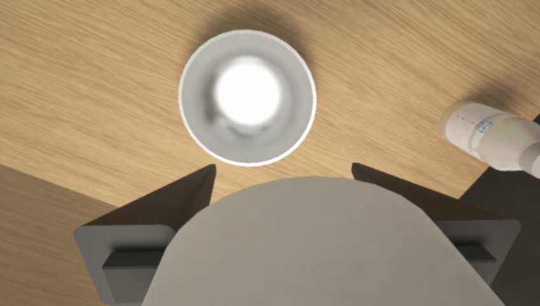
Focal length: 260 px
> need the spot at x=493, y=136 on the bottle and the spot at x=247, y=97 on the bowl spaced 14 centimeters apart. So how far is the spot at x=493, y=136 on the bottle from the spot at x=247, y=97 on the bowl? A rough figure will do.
About 25 centimeters.
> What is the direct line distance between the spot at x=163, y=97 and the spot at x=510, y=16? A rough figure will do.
About 39 centimeters.
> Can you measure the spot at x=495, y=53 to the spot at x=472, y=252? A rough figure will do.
About 32 centimeters.
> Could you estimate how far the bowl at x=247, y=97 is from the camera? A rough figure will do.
About 31 centimeters.
